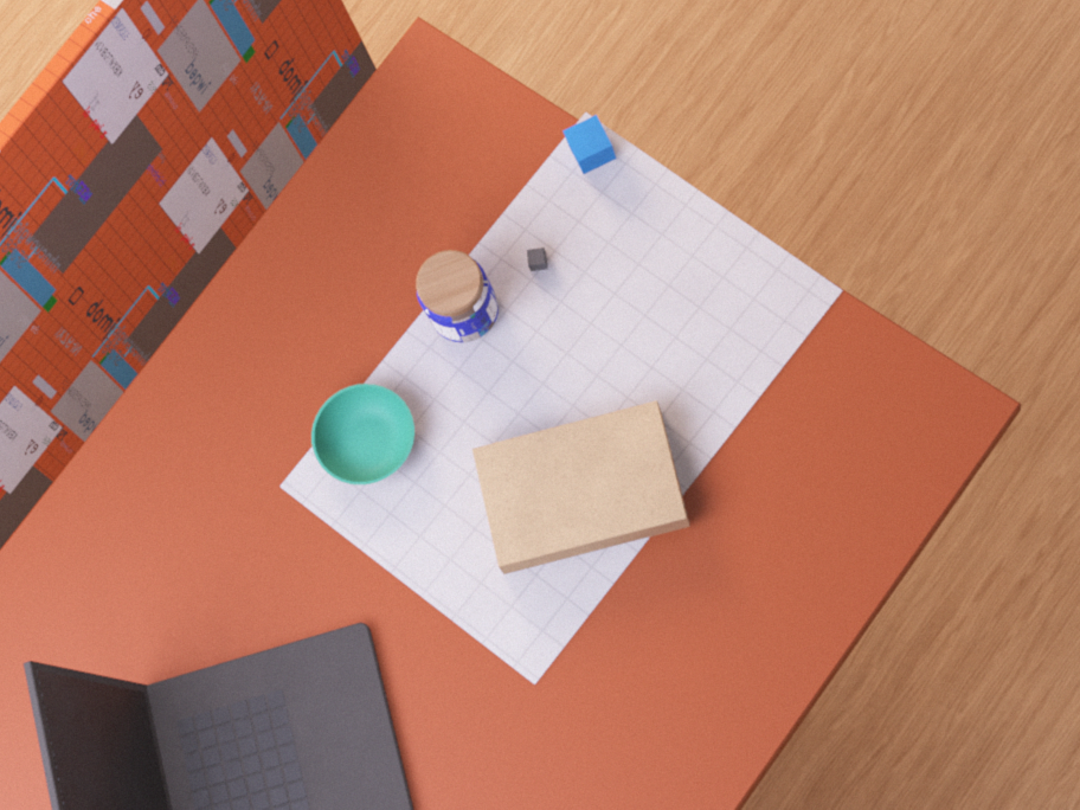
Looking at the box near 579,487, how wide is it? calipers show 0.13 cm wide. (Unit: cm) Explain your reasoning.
0.13 cm can't be right, so I'll go by the picture.
Distance from the camera ≈ 274.6 cm
Edges: (563, 425), (595, 549)
Apparent size = √((595 - 563)² + (549 - 425)²) = 128 px
Focal length ≈ 2730 px
True size = distance from the camera · apparent size / focal length = 274.6 · 128 / 2730 = 12.9 cm
